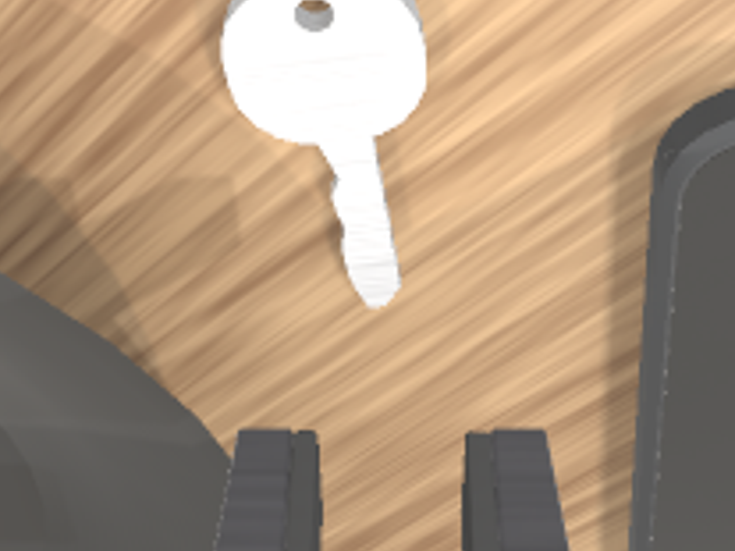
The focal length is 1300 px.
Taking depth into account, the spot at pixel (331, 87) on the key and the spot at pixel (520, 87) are 20 mm apart.
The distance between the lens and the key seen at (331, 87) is 134 mm.
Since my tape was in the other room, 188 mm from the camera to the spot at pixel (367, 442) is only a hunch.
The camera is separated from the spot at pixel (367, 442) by 181 mm.
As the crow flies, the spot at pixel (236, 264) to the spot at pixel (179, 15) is 36 mm.
